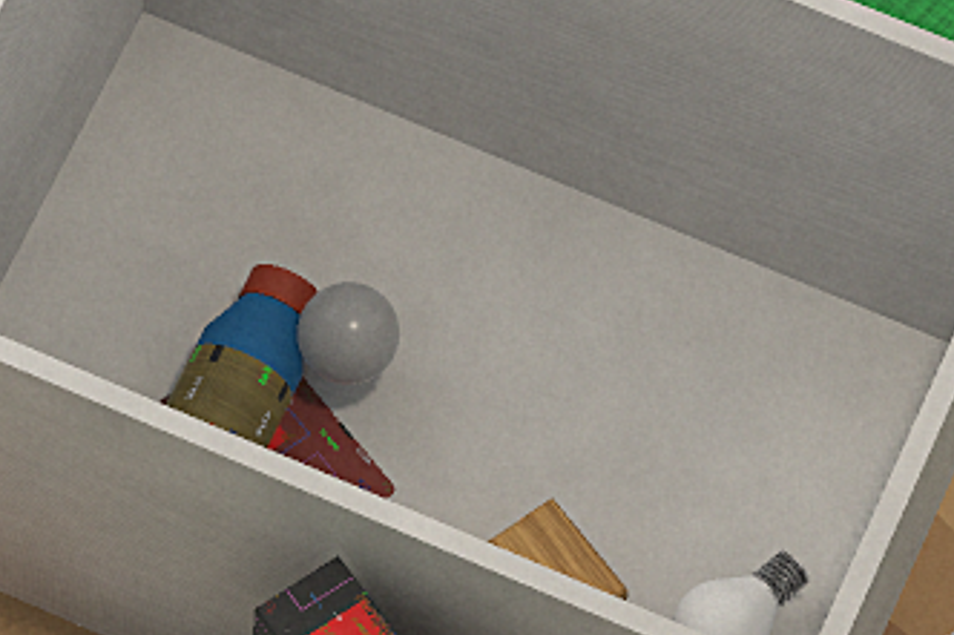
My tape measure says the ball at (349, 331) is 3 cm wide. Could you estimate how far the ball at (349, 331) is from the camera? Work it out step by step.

True size ≈ 3.0 cm (your figure)
Opposite edges: (313, 298), (385, 369)
Size in the image = √((385 − 313)² + (369 − 298)²) = 101 px
Focal length ≈ 6070 px
Distance = focal length × true size ÷ size in the image = 6070 × 3.0 ÷ 101 = 180.3 cm
